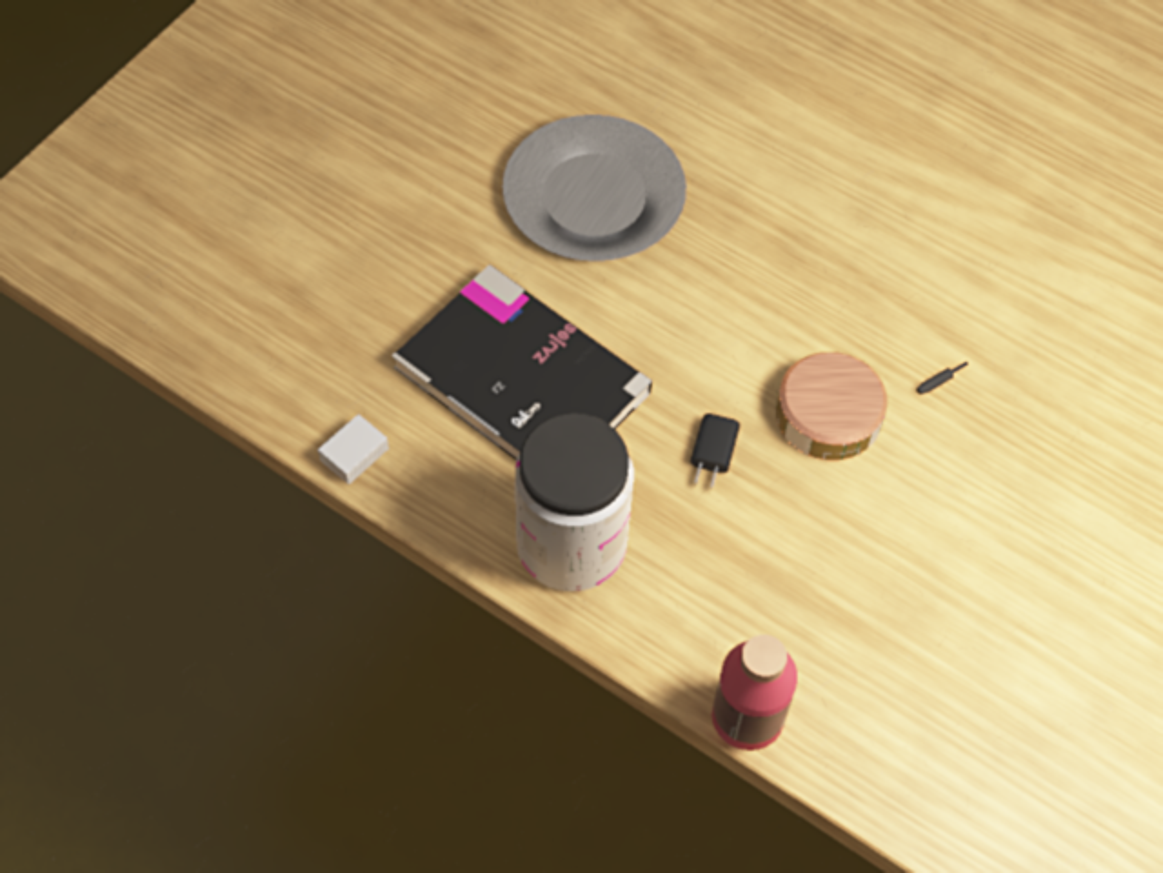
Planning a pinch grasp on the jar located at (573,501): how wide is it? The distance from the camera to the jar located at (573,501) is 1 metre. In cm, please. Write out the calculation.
Distance from the camera ≈ 100.0 cm (from the question)
Endpoints: (516, 501), (629, 501)
Size in the image = 629 - 516 = 113 px
Focal length ≈ 1810 px
True size = distance from the camera * size in the image / focal length = 100.0 * 113 / 1810 = 6.2 cm
